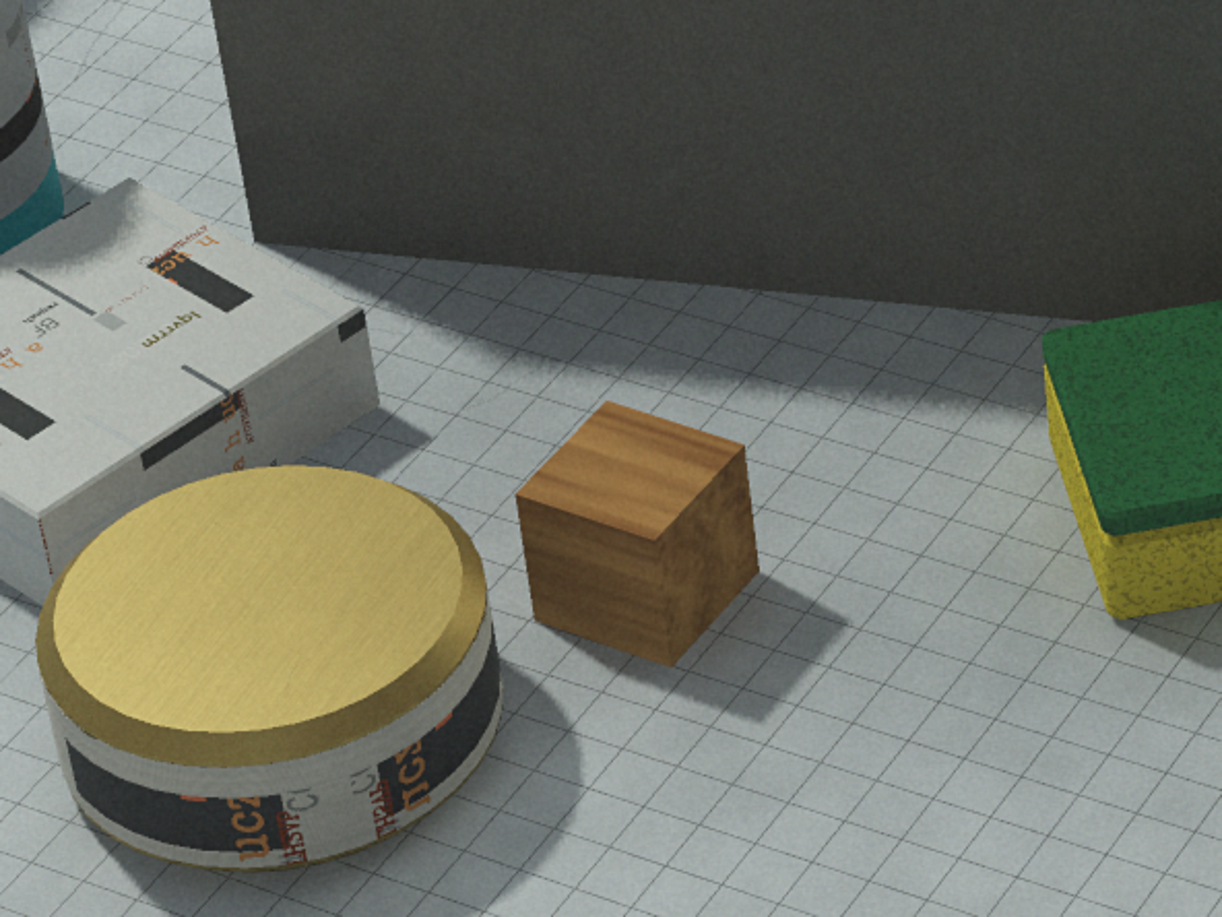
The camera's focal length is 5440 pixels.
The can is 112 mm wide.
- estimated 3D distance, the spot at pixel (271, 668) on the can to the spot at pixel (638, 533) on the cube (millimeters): 102
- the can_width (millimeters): 112
